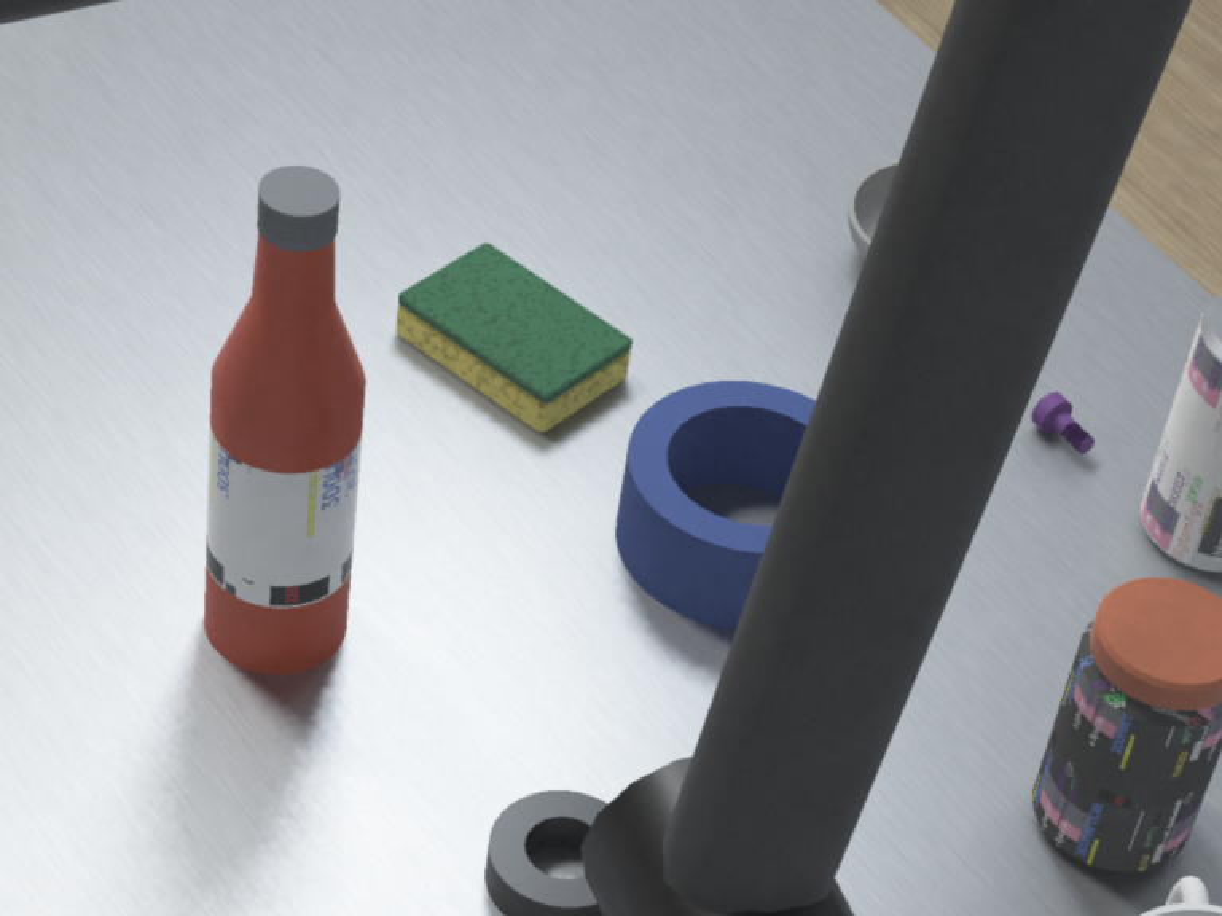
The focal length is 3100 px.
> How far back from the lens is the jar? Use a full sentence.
Along the camera's viewing axis, the jar is 122 centimetres out.
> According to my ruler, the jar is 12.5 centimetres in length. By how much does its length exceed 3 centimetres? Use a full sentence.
That comes to 9.5 centimetres.
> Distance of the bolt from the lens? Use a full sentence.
The bolt is at a depth of 146.2 centimetres.
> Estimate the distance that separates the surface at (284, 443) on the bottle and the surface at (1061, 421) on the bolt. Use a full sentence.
From the surface at (284, 443) on the bottle to the surface at (1061, 421) on the bolt it is 41.7 centimetres.
